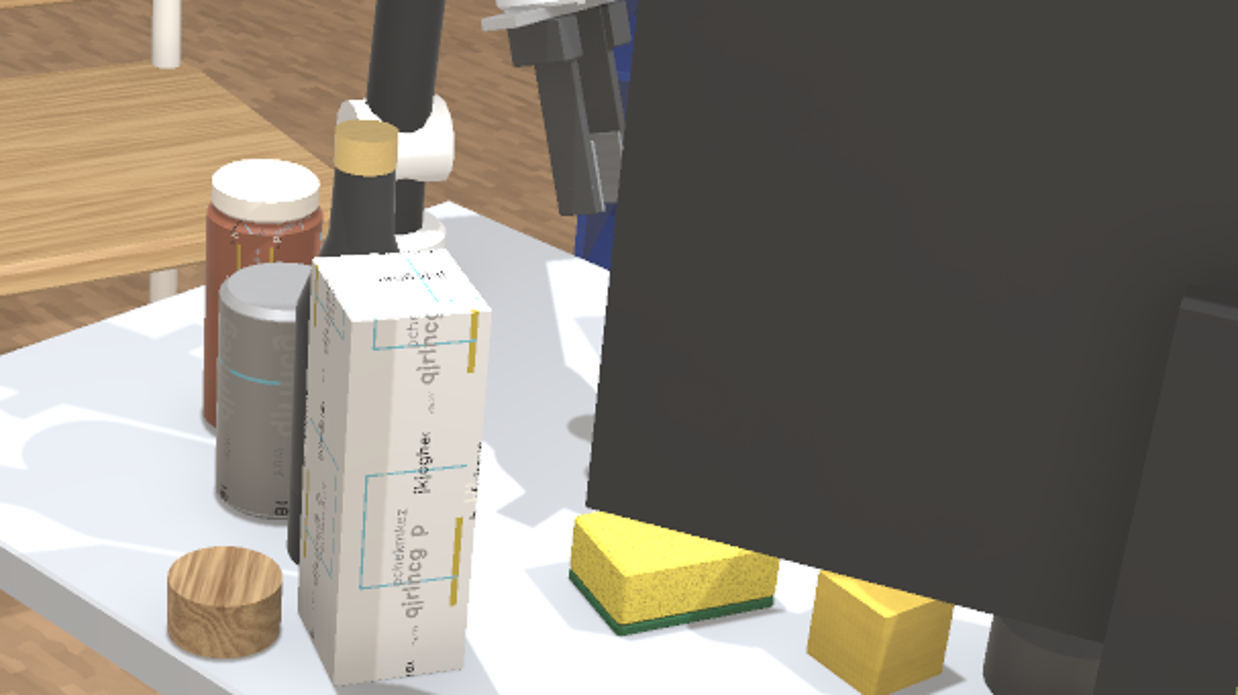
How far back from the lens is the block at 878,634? 111.5 cm
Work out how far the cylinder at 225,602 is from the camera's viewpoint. 109.9 cm
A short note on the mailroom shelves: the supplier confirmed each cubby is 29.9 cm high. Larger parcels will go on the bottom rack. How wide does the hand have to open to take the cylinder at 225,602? 5.2 cm
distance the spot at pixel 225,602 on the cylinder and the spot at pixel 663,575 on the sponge 21.4 cm
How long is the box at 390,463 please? 20.3 cm
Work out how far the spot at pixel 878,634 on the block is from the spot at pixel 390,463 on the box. 25 cm
